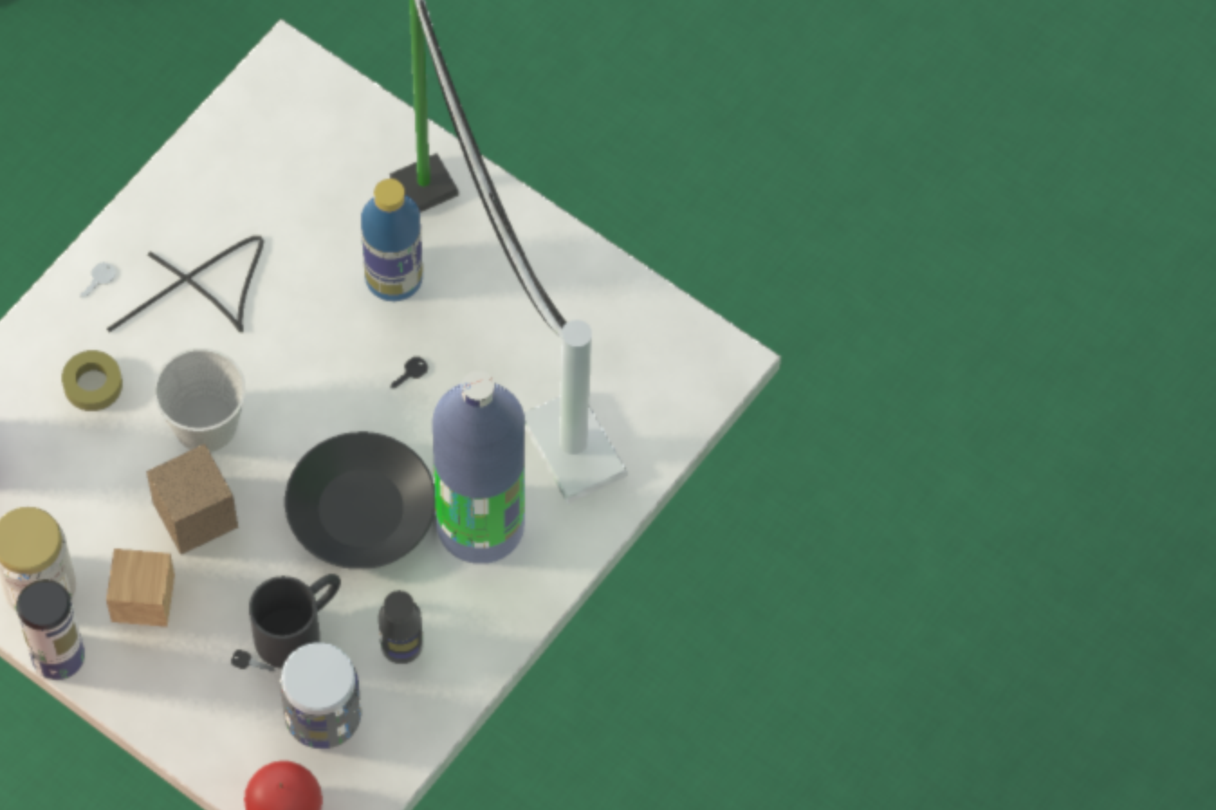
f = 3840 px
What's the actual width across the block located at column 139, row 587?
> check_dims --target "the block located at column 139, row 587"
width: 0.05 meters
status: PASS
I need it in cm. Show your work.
True size = 5.0 cm, as given
So the width is 5.0 cm.
